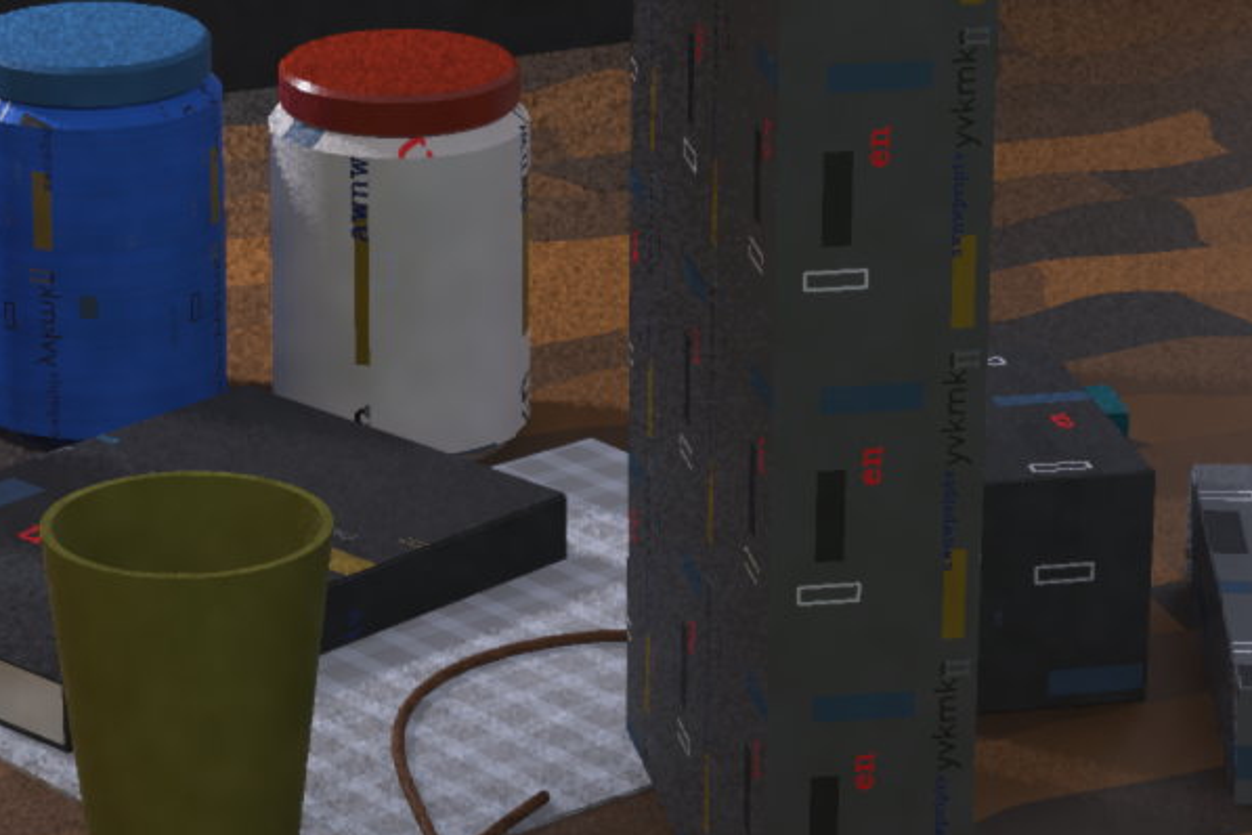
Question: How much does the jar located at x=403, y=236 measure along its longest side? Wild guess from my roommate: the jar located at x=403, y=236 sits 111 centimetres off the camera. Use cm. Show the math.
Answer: Depth ≈ 191.4 cm
Endpoints: (399, 30), (399, 435)
Size in the image = 435 - 30 = 405 px
Focal length ≈ 5670 px
Physical size = depth × size in the image / focal length = 191.4 × 405 / 5670 = 13.7 cm
